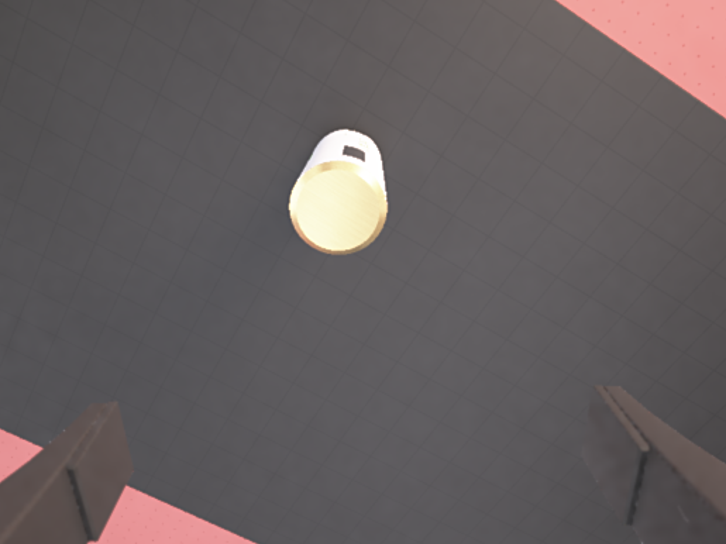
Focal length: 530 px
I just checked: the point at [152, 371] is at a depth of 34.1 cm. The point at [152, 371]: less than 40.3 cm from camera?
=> Yes
